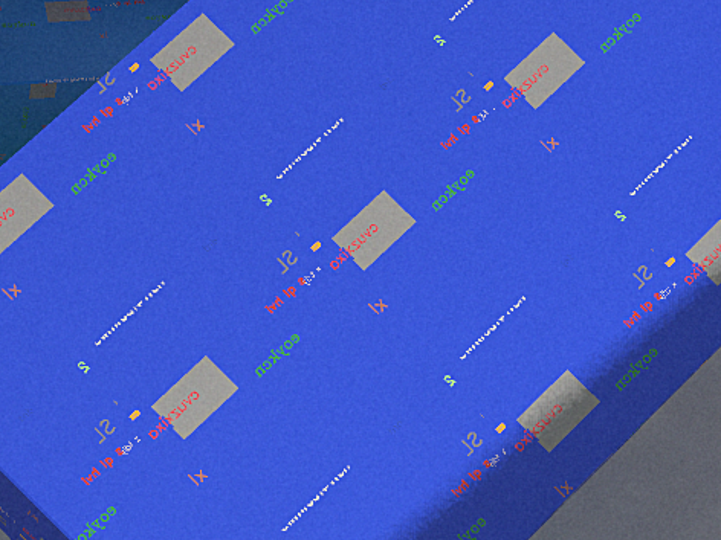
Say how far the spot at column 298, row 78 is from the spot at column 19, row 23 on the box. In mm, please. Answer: 172 mm
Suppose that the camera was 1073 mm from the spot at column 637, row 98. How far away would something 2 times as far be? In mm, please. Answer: 2146 mm
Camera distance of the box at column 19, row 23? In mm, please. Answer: 1177 mm
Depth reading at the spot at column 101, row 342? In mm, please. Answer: 1015 mm
